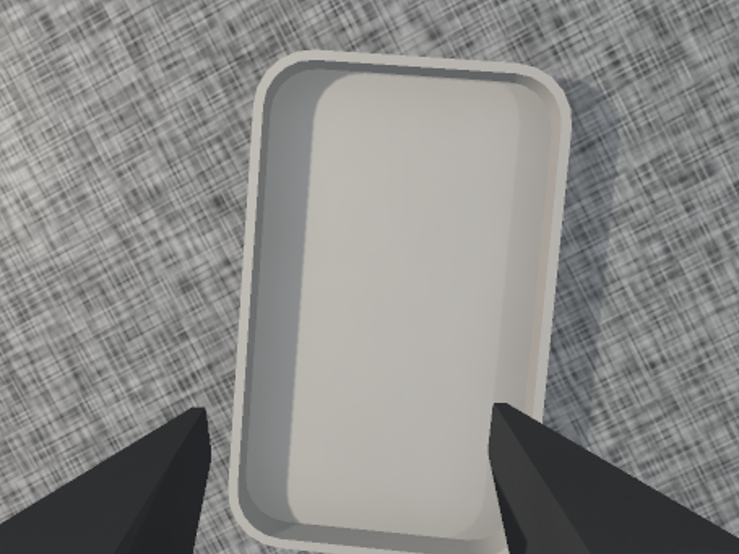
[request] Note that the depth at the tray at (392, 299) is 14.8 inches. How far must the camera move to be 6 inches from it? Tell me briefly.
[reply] It works out to 8.8 inches.
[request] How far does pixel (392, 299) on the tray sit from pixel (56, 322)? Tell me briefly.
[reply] Straight line: 8.9 inches.
